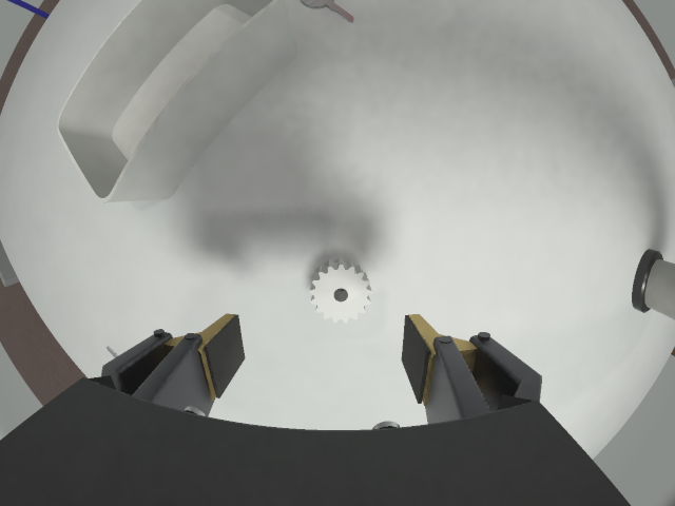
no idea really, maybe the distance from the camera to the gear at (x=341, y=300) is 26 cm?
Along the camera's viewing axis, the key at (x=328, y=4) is 14.5 cm out.
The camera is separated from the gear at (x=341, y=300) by 17.3 cm.
